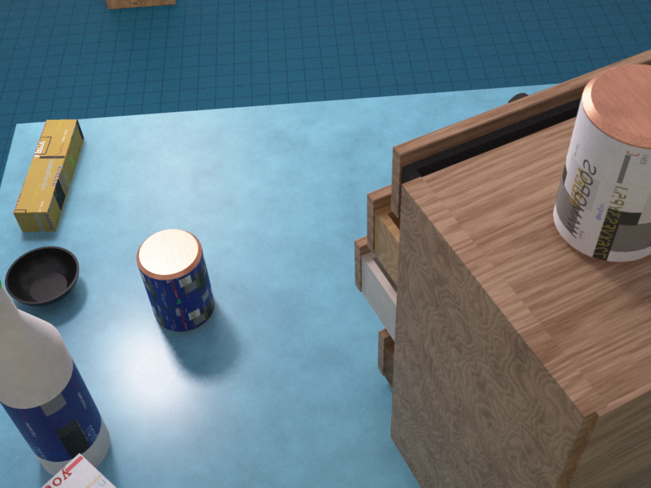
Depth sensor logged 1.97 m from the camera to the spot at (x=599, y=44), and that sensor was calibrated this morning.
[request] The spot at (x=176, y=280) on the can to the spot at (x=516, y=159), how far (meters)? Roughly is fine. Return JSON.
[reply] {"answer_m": 0.38}
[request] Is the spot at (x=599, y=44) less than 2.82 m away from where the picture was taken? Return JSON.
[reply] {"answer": true}
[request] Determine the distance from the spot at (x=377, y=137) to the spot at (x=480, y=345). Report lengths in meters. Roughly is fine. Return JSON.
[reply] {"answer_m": 0.57}
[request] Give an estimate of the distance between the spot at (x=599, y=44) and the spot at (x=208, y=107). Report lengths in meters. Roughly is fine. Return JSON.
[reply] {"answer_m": 0.93}
